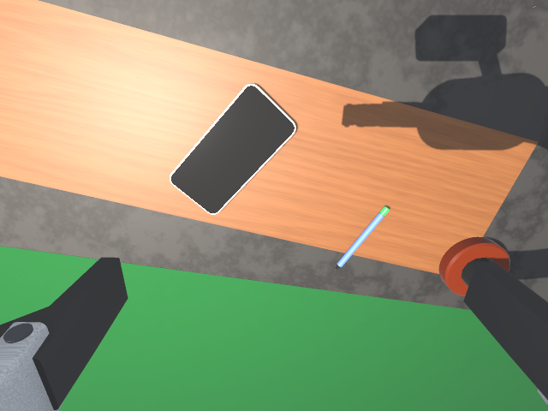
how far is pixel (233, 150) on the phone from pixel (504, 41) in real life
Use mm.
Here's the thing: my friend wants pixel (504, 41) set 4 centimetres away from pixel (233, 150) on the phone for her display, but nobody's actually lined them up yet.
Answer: 325 mm
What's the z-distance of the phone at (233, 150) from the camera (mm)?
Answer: 372 mm
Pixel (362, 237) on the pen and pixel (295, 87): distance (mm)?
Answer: 214 mm
